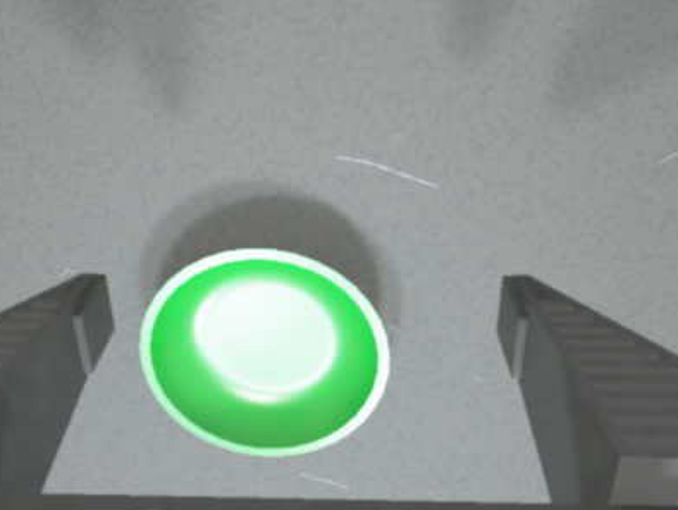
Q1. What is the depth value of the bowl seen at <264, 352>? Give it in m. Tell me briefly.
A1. Close to 0.248 meters.

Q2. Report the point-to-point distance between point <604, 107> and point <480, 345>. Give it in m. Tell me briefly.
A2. Looks like 0.087 meters.

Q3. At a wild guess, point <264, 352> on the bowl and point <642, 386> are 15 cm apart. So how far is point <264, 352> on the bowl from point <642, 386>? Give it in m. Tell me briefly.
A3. Straight line: 0.145 meters.

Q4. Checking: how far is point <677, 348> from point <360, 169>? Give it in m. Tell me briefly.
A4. About 0.124 meters, straight-line.

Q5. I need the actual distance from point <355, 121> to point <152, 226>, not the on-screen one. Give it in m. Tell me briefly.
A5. Around 0.074 meters.

